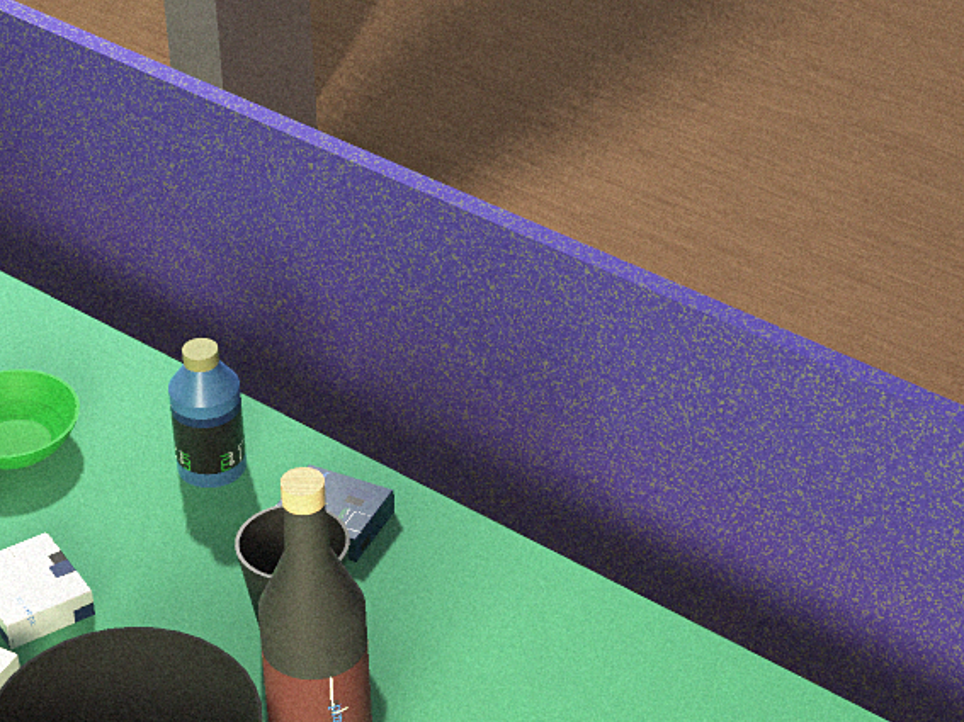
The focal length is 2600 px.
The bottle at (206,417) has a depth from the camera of 217cm.
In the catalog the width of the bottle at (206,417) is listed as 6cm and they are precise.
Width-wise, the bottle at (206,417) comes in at 6cm.
